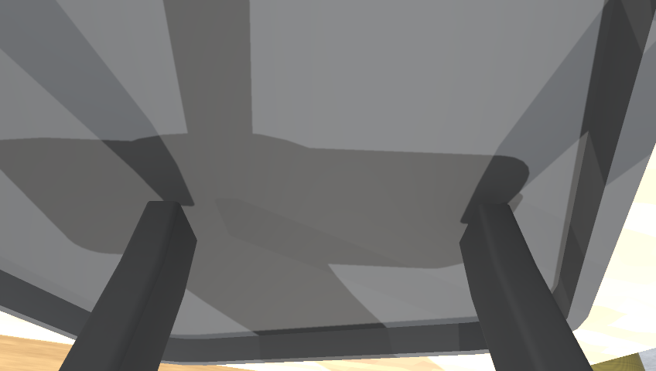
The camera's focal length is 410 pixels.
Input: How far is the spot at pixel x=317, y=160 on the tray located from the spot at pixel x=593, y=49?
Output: 6.5 centimetres.
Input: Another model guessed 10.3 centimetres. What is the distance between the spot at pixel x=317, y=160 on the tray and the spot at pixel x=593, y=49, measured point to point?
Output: 6.5 centimetres.
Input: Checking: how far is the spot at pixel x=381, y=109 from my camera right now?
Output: 9.4 centimetres.
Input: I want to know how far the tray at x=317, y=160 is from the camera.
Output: 11 centimetres.
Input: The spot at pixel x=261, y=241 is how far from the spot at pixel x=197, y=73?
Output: 7.3 centimetres.
